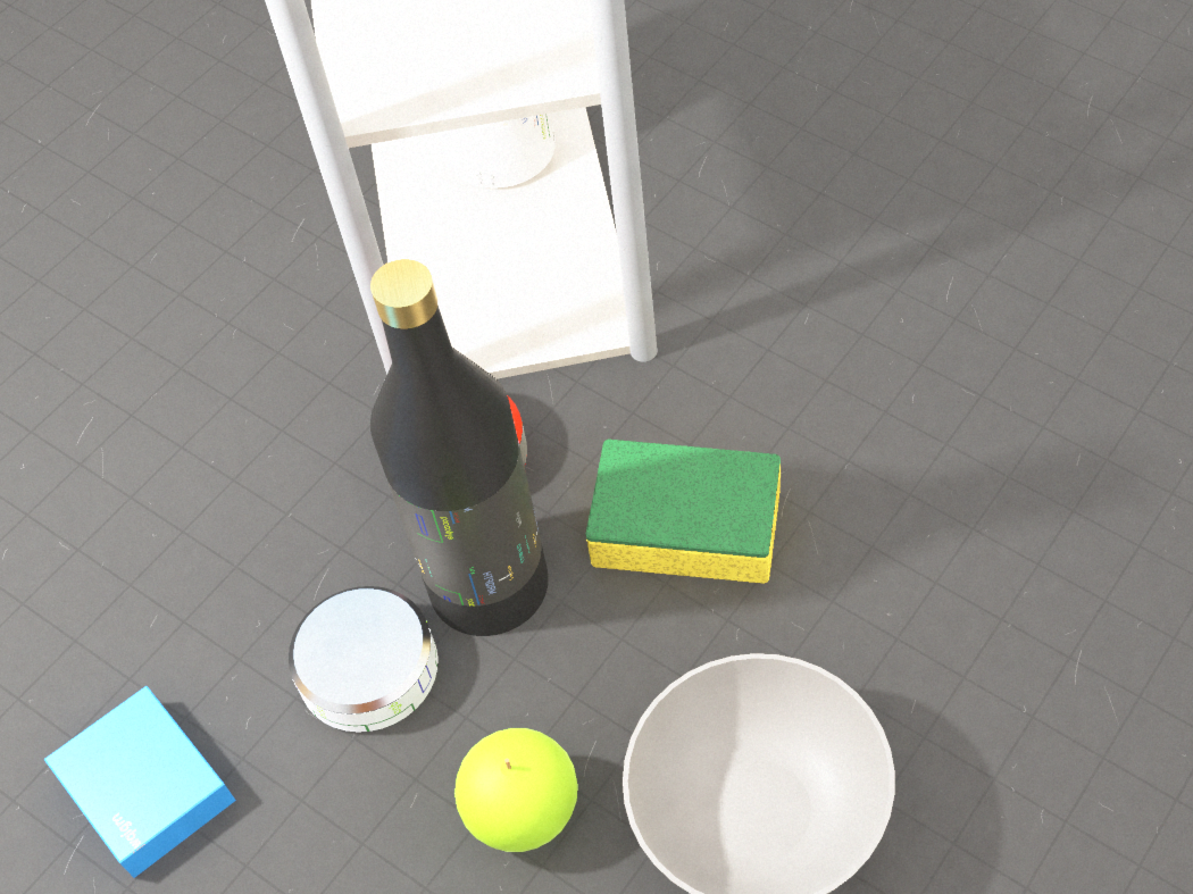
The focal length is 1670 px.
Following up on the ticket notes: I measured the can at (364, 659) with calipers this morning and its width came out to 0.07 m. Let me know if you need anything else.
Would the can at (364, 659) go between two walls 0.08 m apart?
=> yes
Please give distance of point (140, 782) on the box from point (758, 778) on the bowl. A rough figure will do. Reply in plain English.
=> Straight line: 0.3 m.
